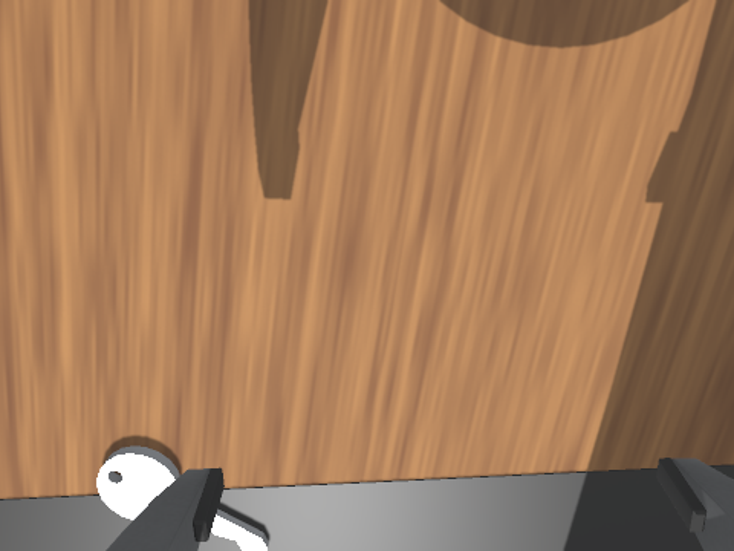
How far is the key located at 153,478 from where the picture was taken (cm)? ~17.9 centimetres.
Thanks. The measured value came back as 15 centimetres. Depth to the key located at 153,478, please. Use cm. 15 centimetres.
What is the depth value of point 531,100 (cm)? ~12.1 centimetres.
